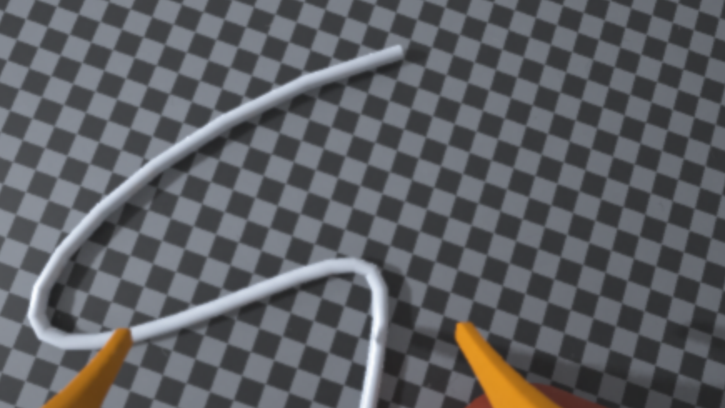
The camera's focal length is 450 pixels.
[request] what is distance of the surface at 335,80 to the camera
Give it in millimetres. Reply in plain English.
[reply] Its depth is about 187 millimeters.
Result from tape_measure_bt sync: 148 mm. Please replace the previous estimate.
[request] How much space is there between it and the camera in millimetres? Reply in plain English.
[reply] Depth: 148 millimeters.
